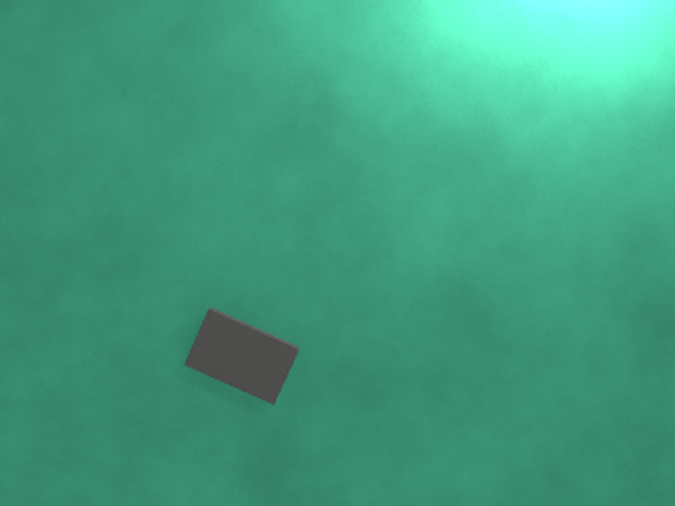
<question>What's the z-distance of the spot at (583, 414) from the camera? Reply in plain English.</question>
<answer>The camera is 46.4 cm from the spot at (583, 414).</answer>
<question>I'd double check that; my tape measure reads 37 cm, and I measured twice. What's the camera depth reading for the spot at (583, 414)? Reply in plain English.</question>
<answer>No need to estimate: it's 37 cm.</answer>
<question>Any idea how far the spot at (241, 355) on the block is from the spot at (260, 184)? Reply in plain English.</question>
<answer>It comes to 5.9 cm.</answer>
